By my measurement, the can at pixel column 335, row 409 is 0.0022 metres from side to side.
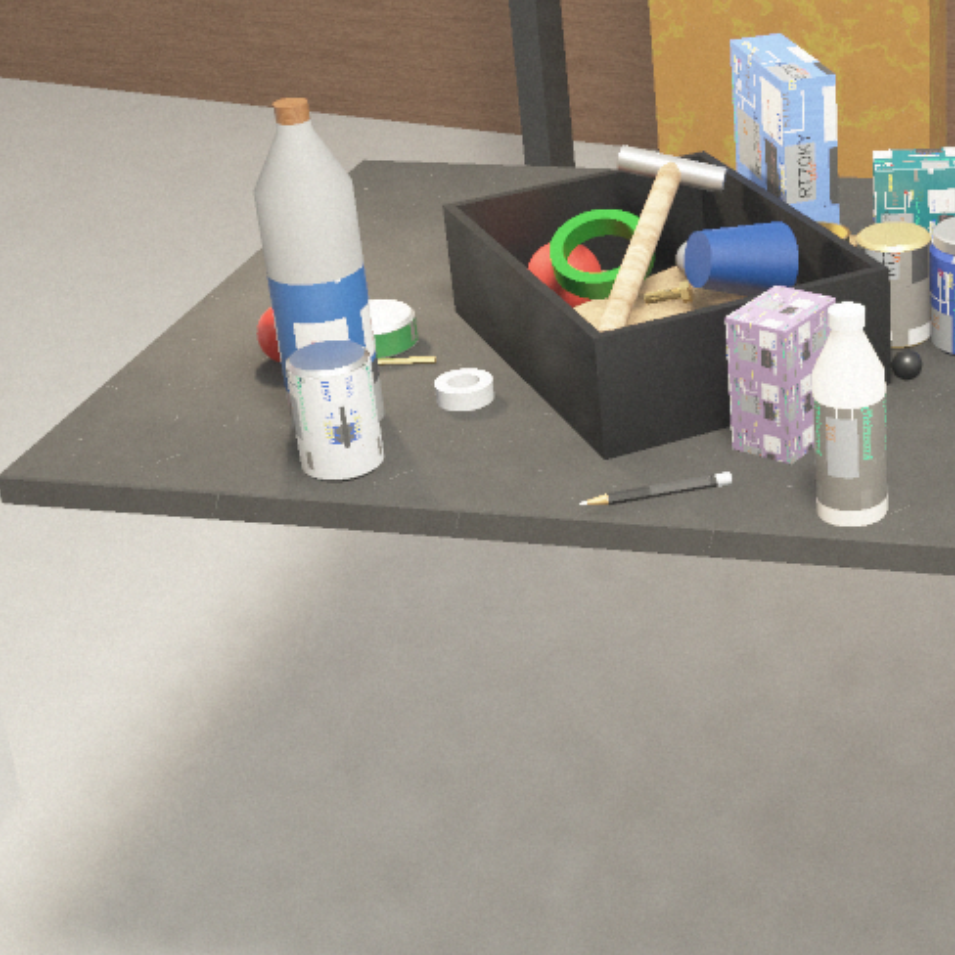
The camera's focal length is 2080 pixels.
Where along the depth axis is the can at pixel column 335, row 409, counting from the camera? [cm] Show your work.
0.0022 metres can't be right, so I'll go by the picture.
Real size ≈ 7.1 cm
Endpoints: (294, 416), (376, 405)
Apparent size = √((376 − 294)² + (416 − 405)²) = 83 px
Depth = focal length × real size ÷ apparent size = 2080 × 7.1 ÷ 83 = 177.9 cm
